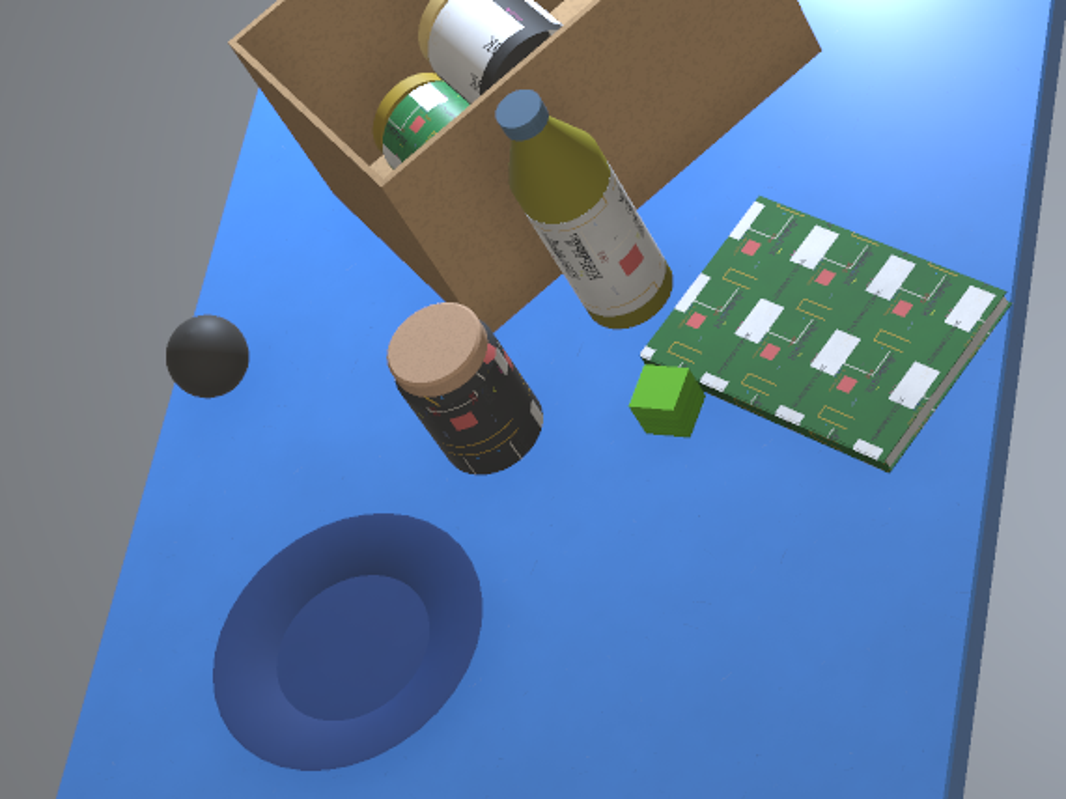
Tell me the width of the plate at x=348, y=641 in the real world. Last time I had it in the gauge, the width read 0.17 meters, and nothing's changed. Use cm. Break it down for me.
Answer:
True size = 17.0 cm (from the question)
So the width is 17.0 cm.
